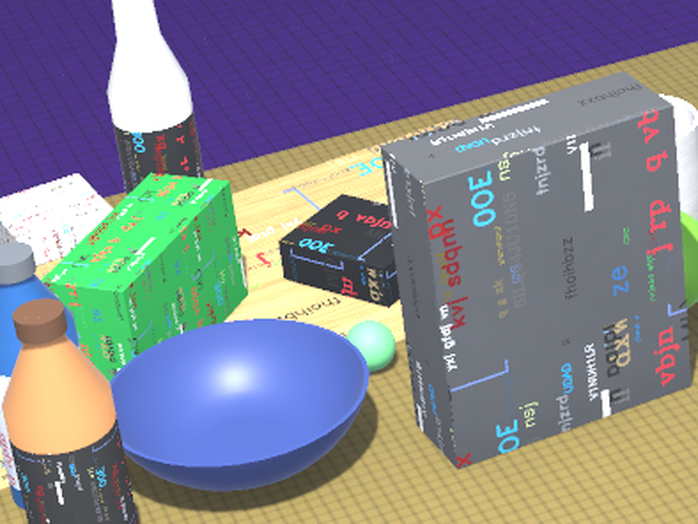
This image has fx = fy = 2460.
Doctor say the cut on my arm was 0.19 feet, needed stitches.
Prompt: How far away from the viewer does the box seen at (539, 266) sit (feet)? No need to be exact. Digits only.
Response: 5

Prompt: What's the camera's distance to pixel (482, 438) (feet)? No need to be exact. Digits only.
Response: 5

